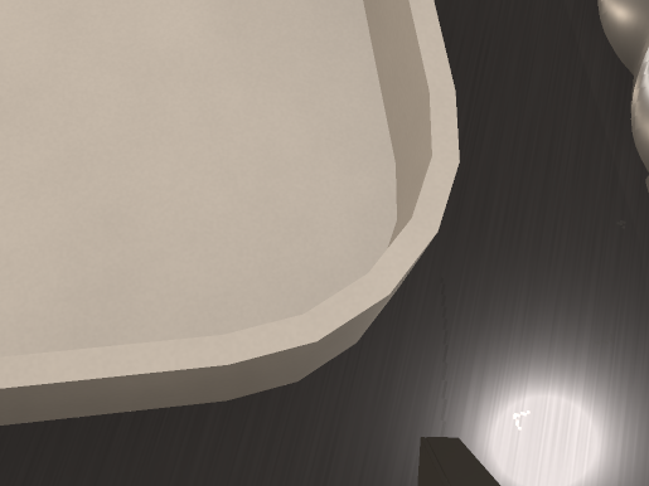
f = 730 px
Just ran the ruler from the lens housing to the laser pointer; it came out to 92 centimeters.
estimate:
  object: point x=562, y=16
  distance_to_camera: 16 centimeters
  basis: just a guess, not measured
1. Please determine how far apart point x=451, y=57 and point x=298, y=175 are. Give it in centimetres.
4.6
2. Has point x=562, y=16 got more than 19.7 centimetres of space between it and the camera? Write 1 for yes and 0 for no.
0
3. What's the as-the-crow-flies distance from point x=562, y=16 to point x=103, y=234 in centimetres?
11.2
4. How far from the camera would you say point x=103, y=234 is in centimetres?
13.2
